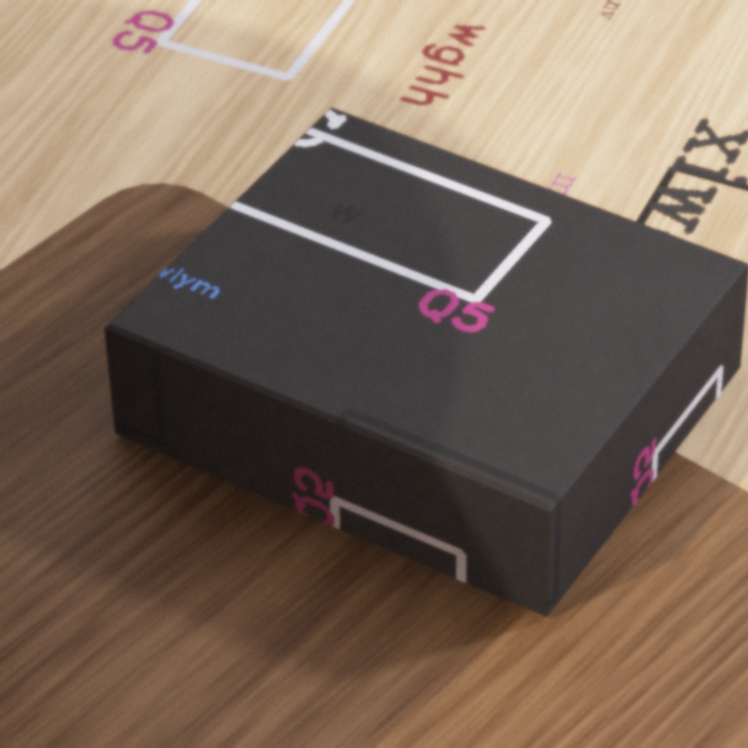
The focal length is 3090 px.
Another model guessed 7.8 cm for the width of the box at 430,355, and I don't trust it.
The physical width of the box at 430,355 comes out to 9.4 cm.
